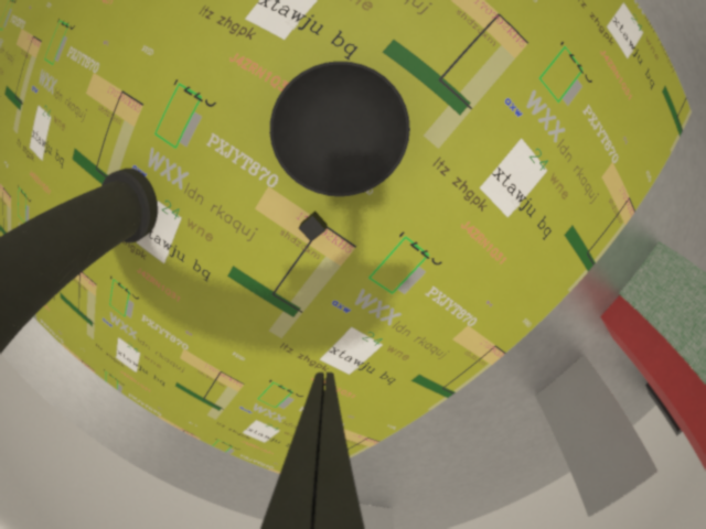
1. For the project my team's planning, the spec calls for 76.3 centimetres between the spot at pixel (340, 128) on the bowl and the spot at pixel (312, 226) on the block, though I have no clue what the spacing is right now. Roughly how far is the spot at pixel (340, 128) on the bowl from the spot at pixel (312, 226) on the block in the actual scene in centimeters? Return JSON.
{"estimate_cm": 9.6}
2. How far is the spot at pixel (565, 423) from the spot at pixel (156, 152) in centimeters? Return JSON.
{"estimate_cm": 194.5}
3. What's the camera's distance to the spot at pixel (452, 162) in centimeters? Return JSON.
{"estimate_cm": 26.2}
